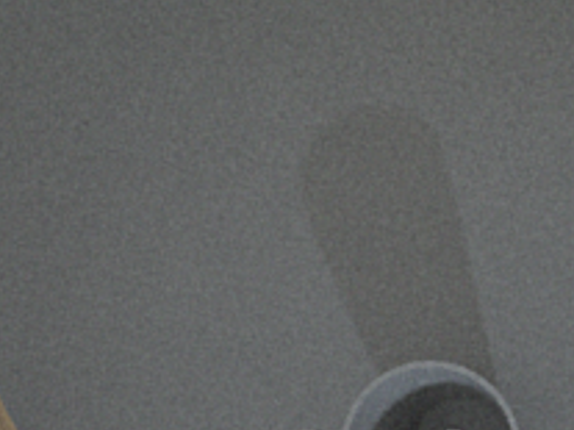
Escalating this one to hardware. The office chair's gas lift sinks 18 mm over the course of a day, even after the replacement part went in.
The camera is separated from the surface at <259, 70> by 499 mm.
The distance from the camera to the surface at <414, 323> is 376 mm.
